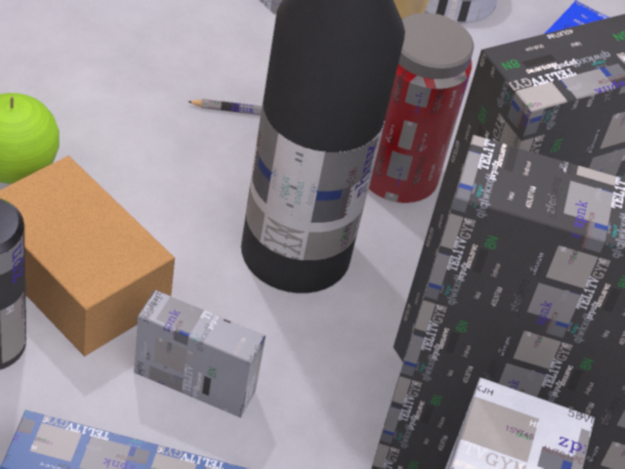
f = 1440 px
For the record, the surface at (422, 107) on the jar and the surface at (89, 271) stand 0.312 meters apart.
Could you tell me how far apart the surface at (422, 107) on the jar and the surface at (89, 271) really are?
The direct distance between the surface at (422, 107) on the jar and the surface at (89, 271) works out to 0.312 meters.

